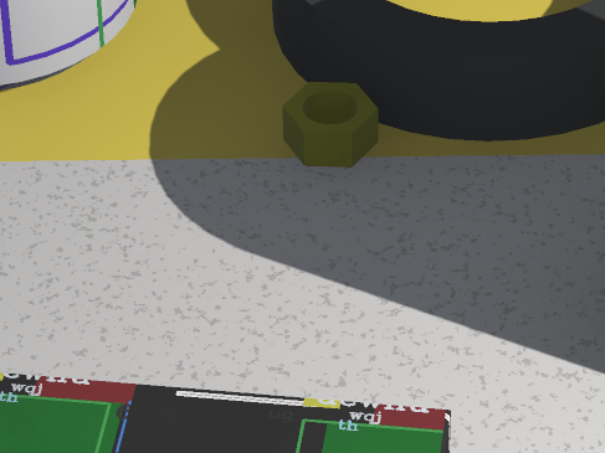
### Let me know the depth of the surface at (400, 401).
about 23.3 inches

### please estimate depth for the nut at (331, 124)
about 25.6 inches

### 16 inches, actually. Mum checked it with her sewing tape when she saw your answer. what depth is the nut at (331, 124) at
16 inches

